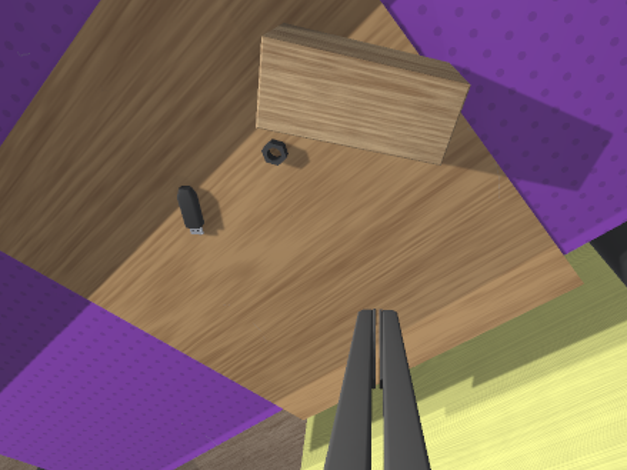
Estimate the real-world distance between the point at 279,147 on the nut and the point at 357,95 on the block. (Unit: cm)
around 7.5 cm

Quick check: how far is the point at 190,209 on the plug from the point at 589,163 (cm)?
around 25.1 cm

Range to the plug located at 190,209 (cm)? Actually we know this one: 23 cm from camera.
23 cm

